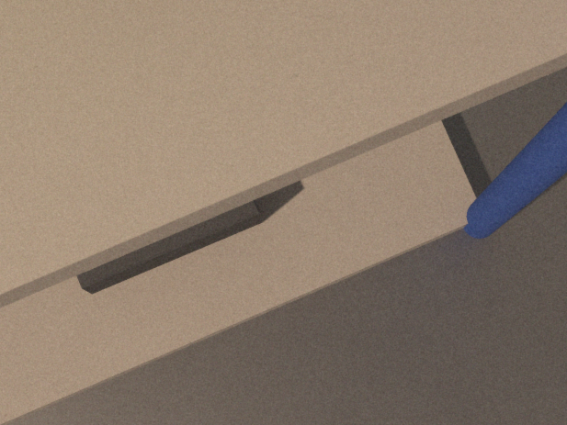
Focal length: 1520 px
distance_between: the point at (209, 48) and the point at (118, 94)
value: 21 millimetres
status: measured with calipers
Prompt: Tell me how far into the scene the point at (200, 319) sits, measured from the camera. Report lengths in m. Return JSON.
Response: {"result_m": 0.711}

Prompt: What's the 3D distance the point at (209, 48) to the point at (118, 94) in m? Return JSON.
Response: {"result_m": 0.021}

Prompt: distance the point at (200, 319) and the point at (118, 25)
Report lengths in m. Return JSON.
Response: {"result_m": 0.406}

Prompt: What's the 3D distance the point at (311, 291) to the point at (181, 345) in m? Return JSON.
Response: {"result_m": 0.066}

